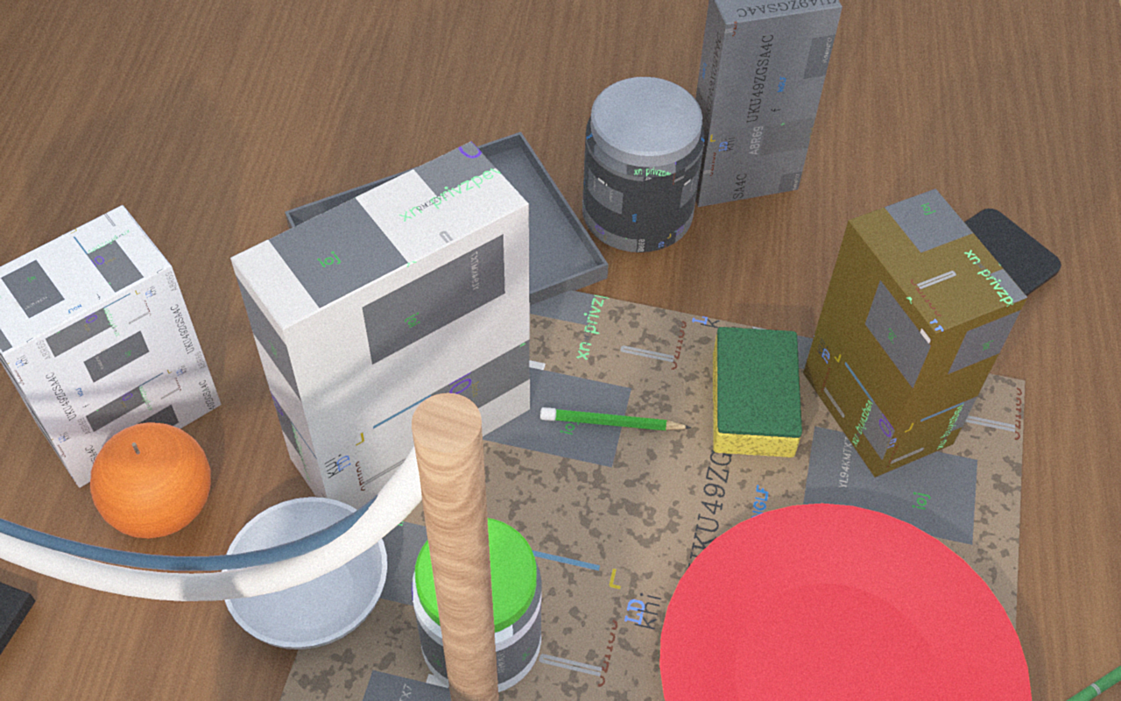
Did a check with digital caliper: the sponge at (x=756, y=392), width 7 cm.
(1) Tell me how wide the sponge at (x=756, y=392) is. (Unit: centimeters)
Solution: 7 cm
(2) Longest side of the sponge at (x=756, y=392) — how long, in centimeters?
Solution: approx. 11 cm
